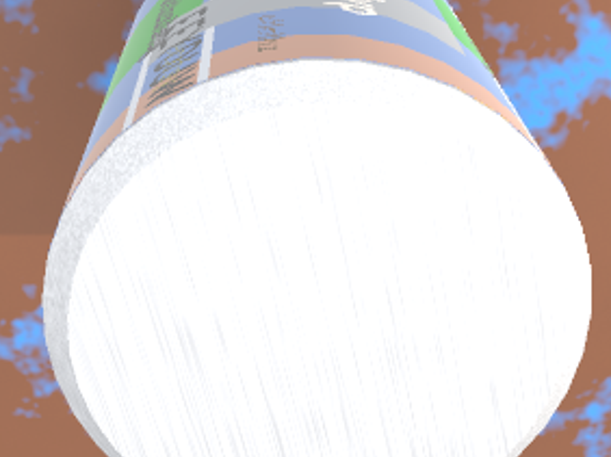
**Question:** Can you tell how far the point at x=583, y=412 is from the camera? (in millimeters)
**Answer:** Approx. 284 mm.

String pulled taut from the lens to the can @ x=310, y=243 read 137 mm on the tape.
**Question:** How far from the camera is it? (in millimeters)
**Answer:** 137 mm.

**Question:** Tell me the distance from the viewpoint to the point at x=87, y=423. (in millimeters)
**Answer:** Approx. 150 mm.

